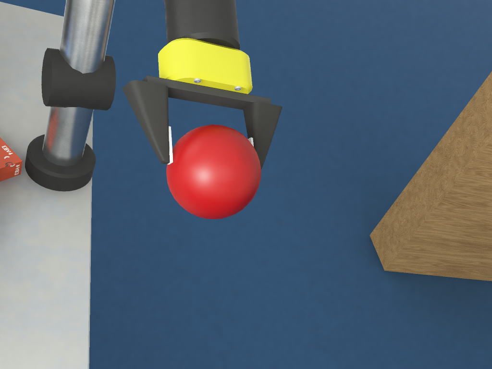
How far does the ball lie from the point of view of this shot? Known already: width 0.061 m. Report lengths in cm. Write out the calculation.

True size = 6.1 cm (from the question)
Edges: (173, 157), (257, 188)
Size in the image = sqrt((257 - 173)^2 + (188 - 157)^2) = 90 px
Focal length ≈ 580 px
Distance from the camera = focal length * true size / size in the image = 580 * 6.1 / 90 = 39.3 cm
